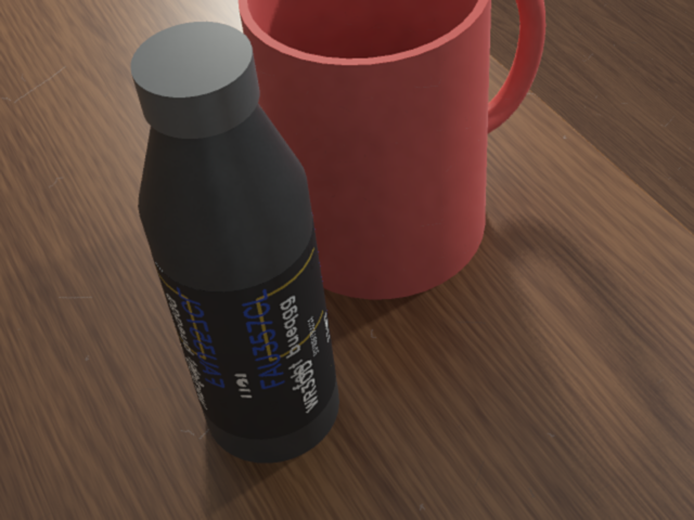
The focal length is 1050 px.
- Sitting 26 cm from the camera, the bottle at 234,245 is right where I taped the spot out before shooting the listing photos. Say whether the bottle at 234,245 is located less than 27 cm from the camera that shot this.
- yes
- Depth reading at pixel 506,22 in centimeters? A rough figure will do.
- It's 155 cm away.
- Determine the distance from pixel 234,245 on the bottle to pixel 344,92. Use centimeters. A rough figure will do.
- Straight line: 7 cm.
